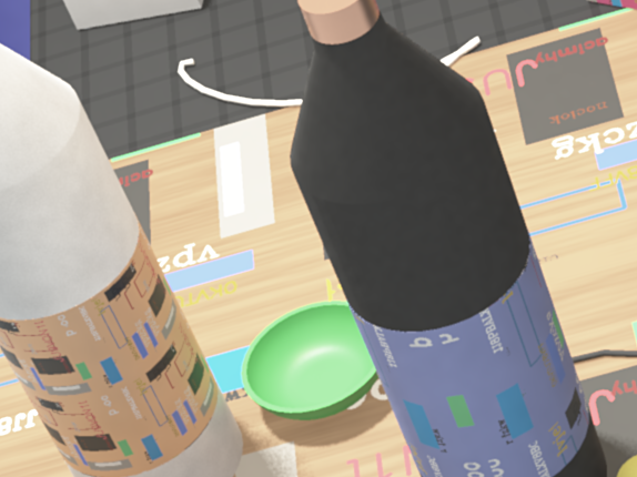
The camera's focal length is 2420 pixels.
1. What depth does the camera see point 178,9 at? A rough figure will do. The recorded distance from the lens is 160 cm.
160 cm
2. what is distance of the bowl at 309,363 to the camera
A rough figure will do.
131 cm
